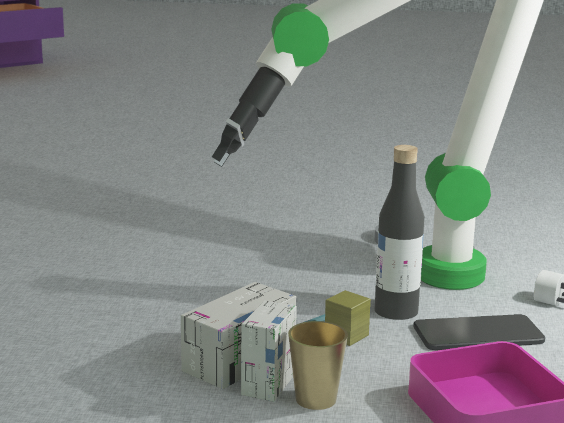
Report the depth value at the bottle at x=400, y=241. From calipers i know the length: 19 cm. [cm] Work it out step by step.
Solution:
Actual span = 19.0 cm (as stated)
Opposite edges: (396, 319), (405, 145)
Apparent span = √((405 - 396)² + (319 - 145)²) = 174 px
Focal length ≈ 1000 px
Depth = focal length × actual span / apparent span = 1000 × 19.0 / 174 = 109.2 cm
